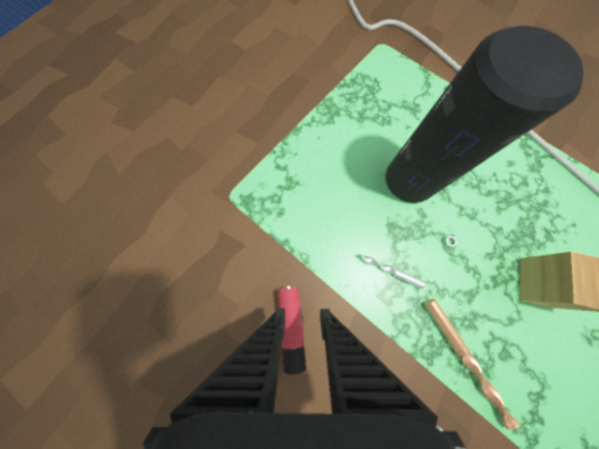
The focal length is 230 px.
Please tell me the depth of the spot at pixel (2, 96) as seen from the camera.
26.7 centimetres

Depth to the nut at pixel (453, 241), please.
22.5 centimetres

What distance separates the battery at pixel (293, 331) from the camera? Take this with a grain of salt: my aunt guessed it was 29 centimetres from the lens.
18.9 centimetres

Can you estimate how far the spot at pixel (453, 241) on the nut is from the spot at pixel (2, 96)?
51.4 centimetres

